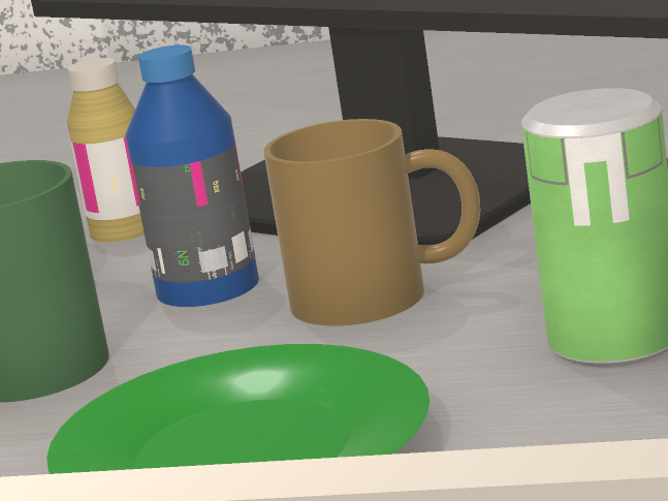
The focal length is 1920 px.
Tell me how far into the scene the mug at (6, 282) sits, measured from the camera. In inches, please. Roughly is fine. ~38 inches
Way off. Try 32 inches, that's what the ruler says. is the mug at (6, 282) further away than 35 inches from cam no
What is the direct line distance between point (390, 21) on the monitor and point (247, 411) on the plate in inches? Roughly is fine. ~11 inches
